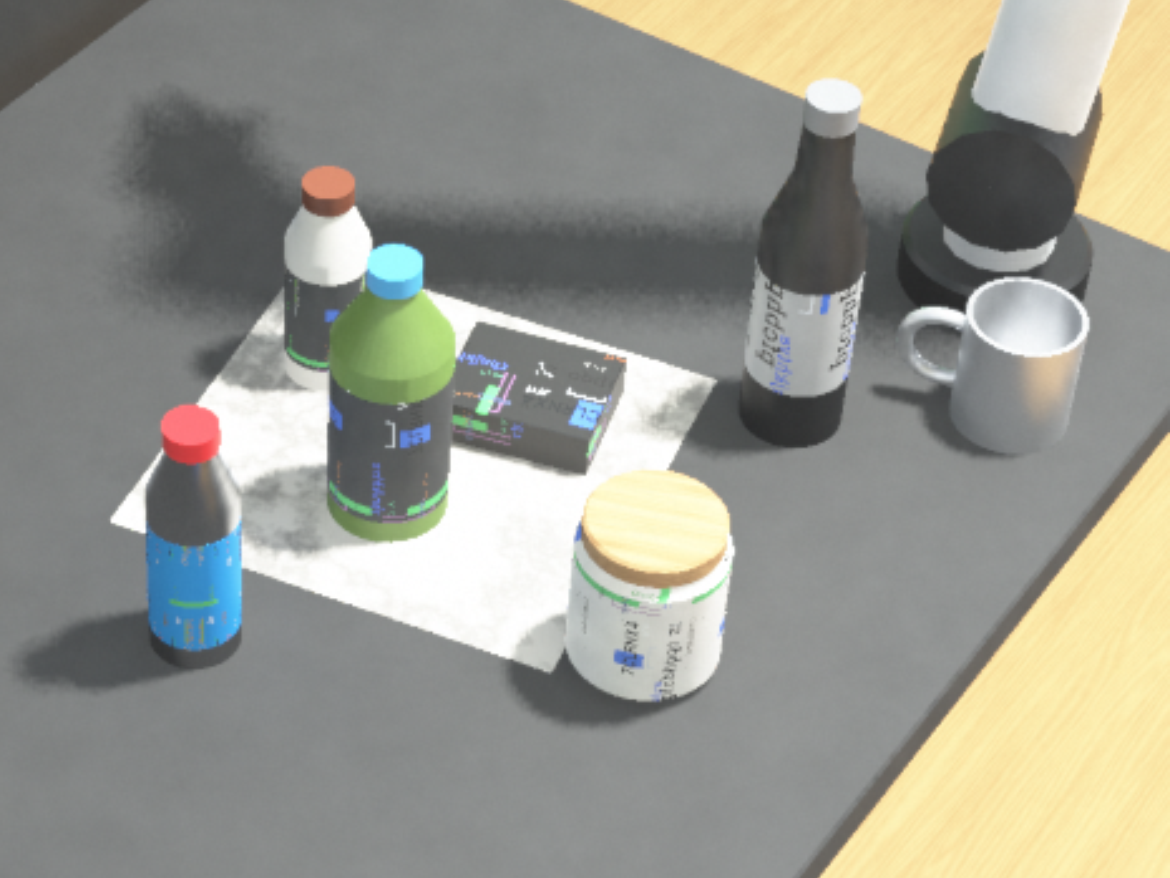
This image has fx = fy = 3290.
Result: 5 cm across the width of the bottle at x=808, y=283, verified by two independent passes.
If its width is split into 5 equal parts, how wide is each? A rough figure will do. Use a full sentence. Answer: Going by the figure you gave, it's 1 cm.
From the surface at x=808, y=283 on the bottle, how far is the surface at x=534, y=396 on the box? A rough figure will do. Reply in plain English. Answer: Straight-line distance, the surface at x=808, y=283 on the bottle to the surface at x=534, y=396 on the box: 15 cm.
